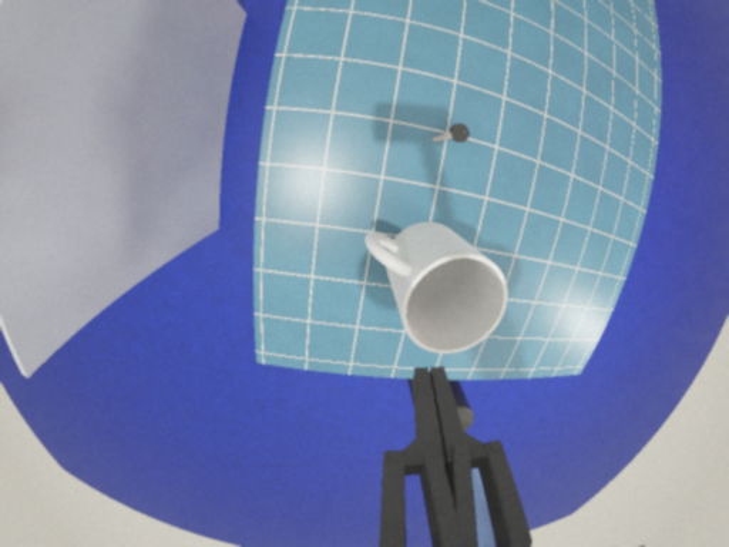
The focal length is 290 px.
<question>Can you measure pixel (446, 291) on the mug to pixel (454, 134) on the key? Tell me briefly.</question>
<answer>Approximately 17.1 centimeters.</answer>
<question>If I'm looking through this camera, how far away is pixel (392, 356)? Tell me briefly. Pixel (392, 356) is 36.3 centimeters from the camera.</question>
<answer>Based on your figure, 36.3 centimeters.</answer>
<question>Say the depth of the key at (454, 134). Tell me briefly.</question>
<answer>The depth is 26 centimeters.</answer>
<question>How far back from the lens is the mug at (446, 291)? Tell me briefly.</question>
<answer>Depth: 32.1 centimeters.</answer>
